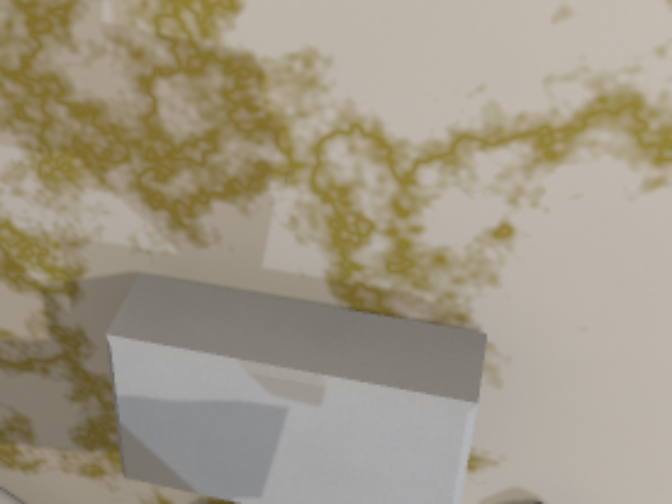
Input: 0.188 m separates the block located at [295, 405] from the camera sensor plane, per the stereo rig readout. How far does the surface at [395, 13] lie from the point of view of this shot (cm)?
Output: 16.2
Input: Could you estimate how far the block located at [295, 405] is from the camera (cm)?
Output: 18.8
